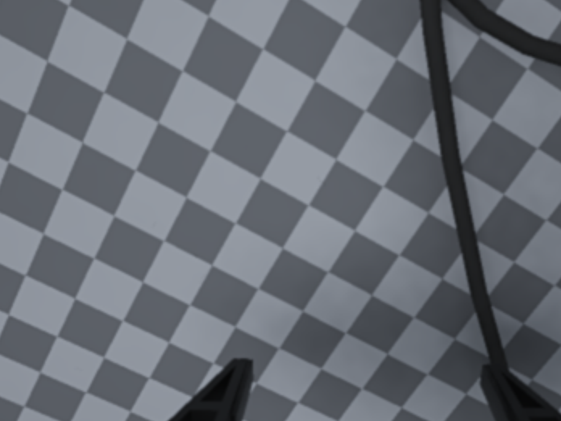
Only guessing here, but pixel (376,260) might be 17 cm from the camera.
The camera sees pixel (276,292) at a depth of 15.6 cm.
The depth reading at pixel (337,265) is 14.9 cm.
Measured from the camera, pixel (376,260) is 14.7 cm away.
